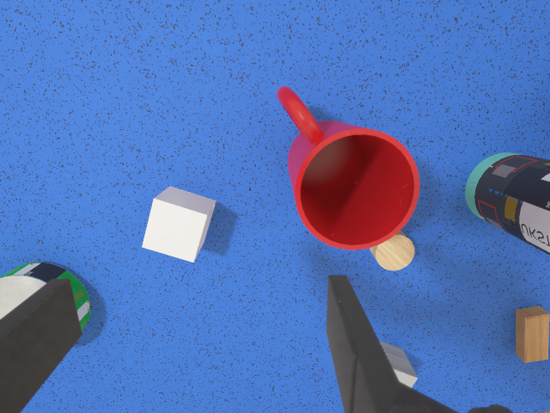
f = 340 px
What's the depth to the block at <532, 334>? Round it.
Its depth is about 32 cm.

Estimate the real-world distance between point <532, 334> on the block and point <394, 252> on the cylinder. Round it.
That's roughly 17 cm.

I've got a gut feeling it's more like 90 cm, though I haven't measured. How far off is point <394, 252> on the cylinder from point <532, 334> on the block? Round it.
I get 17 cm.

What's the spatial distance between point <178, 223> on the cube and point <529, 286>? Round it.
My estimate is 33 cm.

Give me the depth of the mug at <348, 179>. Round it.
Looks like 29 cm.

